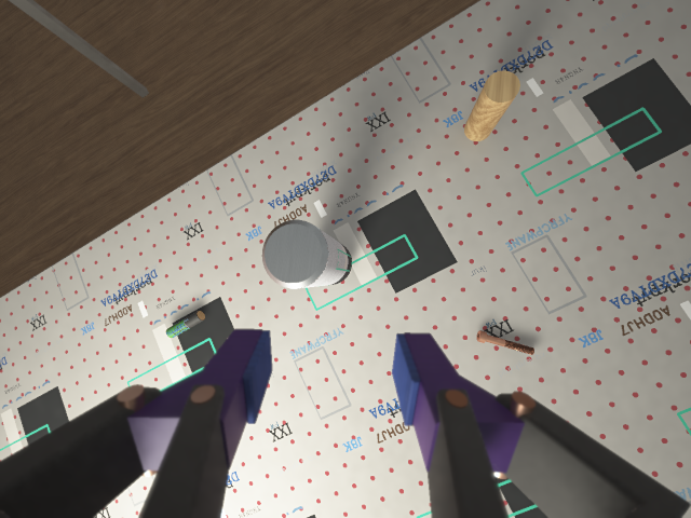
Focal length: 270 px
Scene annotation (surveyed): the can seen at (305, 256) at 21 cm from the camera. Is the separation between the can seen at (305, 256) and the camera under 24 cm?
yes
